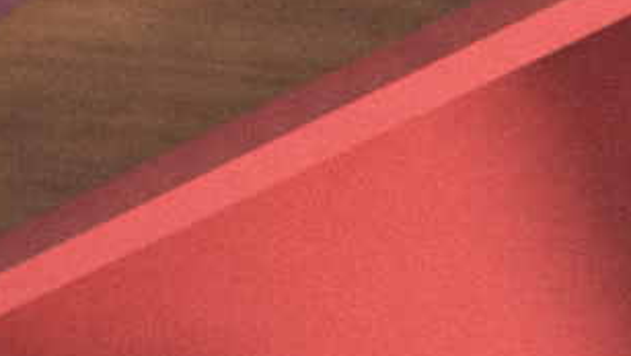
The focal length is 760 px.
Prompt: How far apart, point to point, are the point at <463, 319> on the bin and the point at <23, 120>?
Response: 13.4 cm

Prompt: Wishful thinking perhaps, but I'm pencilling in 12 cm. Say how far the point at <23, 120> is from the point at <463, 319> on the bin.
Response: 13.4 cm

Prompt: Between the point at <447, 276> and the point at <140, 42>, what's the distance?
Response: 10.5 cm

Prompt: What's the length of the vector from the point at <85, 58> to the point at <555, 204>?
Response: 13.3 cm

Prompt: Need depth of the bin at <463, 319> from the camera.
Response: 21.6 cm

